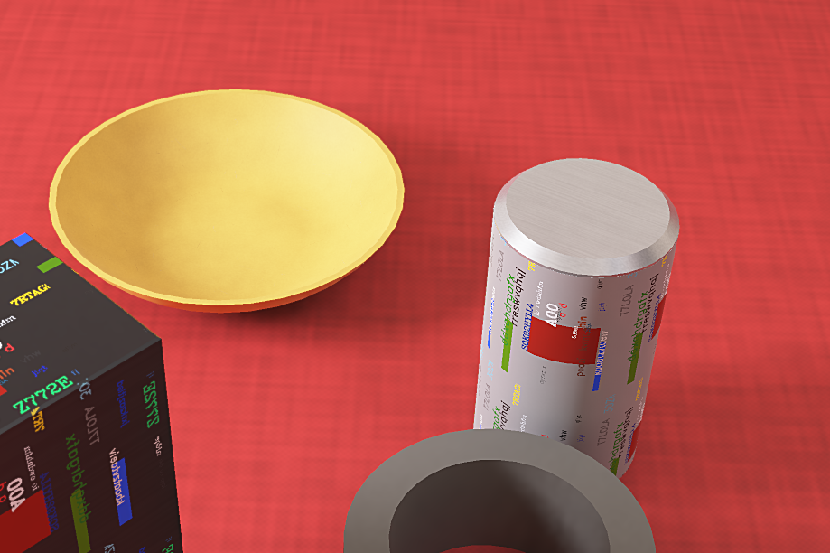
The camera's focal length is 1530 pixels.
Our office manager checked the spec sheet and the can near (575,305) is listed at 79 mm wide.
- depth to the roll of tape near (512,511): 706 mm
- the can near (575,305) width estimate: 79 mm
